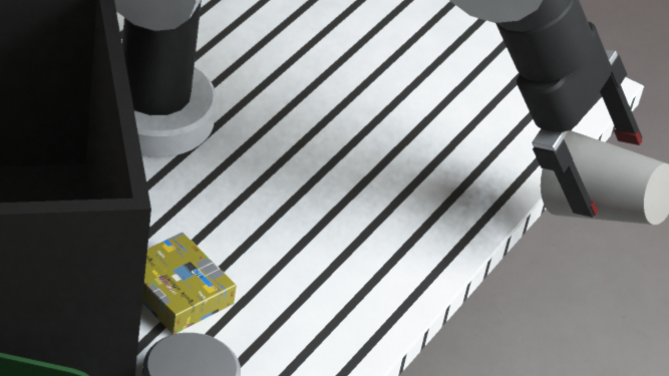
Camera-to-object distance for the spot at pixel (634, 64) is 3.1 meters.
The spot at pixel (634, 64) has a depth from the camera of 3.1 meters.
